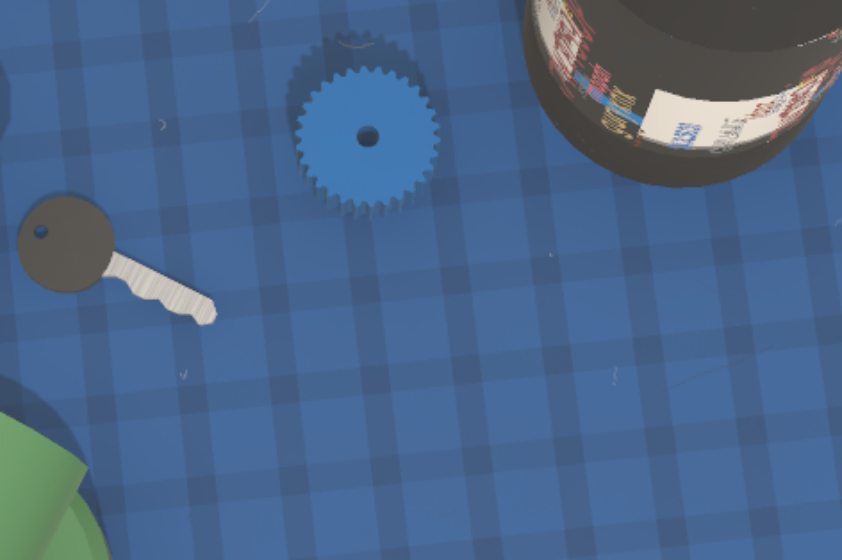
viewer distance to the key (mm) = 946
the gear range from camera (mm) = 939
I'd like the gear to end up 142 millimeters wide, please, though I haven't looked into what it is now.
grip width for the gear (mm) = 39
